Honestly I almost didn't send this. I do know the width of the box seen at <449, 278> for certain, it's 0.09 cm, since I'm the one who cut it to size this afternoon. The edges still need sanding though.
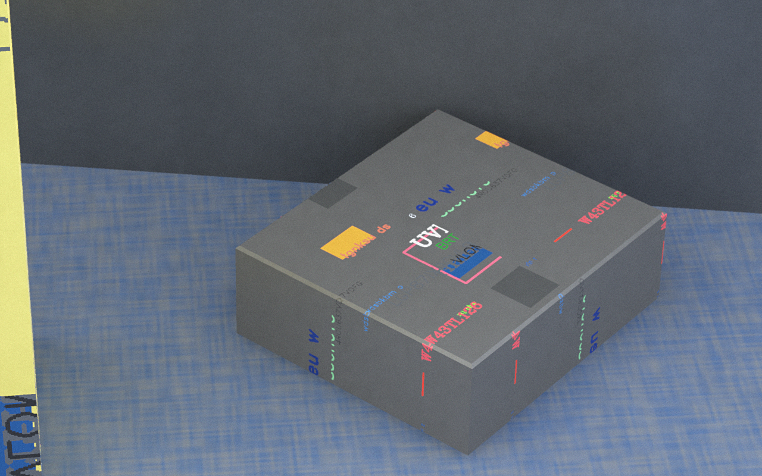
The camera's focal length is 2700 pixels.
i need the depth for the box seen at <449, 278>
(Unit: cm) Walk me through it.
0.09 cm can't be right, so I'll go by the picture.
Physical size: about 8.6 cm
Edge pixels: (309, 197), (595, 349)
Size in the image = sqrt((595 - 309)^2 + (349 - 197)^2) = 324 px
Depth = focal length * physical size / size in the image = 2700 * 8.6 / 324 = 71.7 cm
